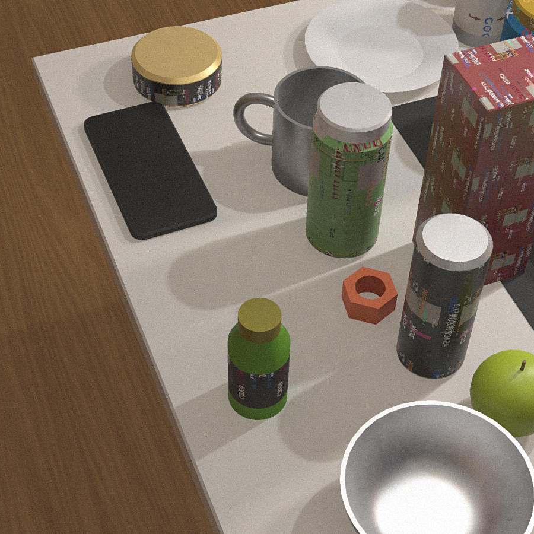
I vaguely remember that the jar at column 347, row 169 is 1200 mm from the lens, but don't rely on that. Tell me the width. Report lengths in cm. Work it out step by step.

Depth ≈ 87.0 cm
Endpoints: (310, 167), (386, 172)
Apparent size = √((386 − 310)² + (172 − 167)²) = 76 px
Focal length ≈ 1120 px
Physical size = depth × apparent size ÷ focal length = 87.0 × 76 ÷ 1120 = 5.9 cm
